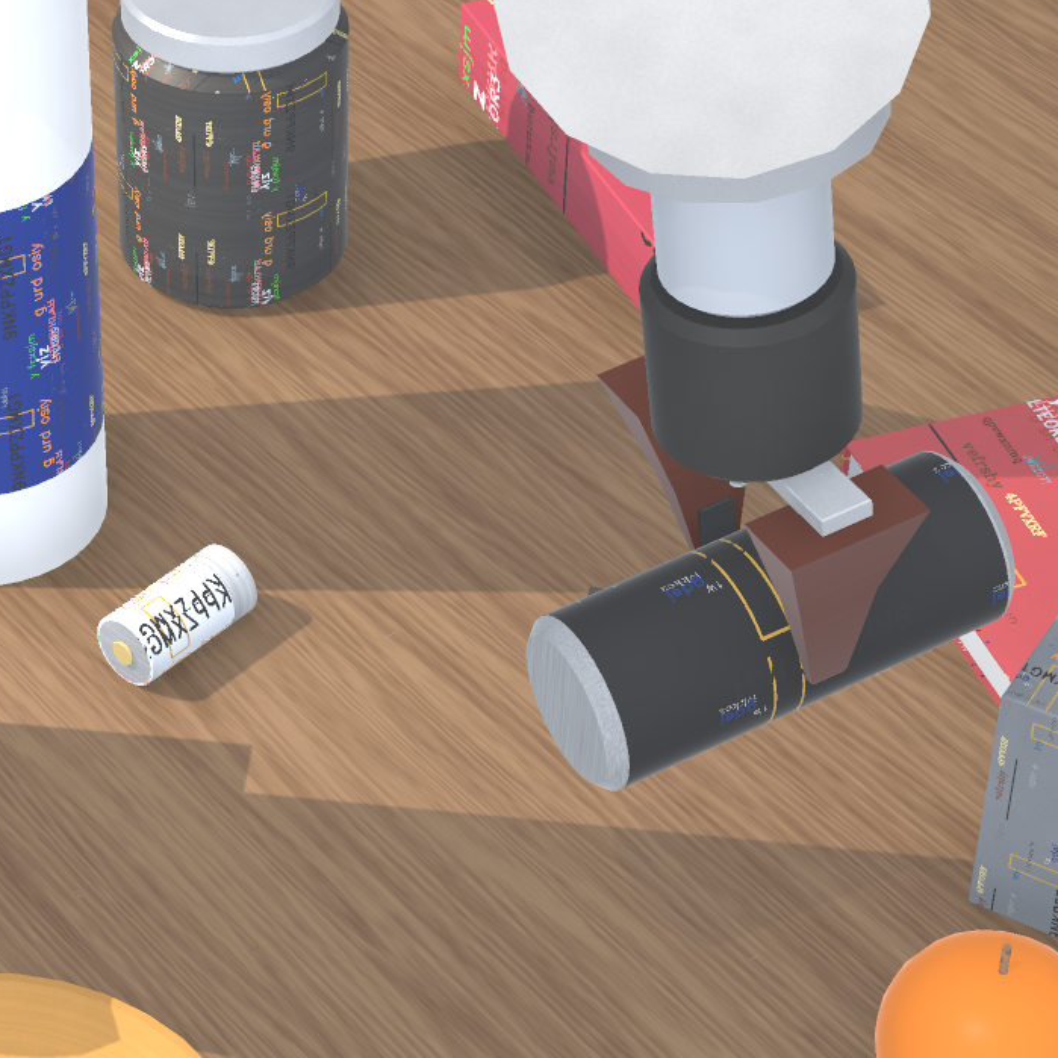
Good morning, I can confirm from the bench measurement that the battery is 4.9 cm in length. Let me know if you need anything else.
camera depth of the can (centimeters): 93
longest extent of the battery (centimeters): 4.9
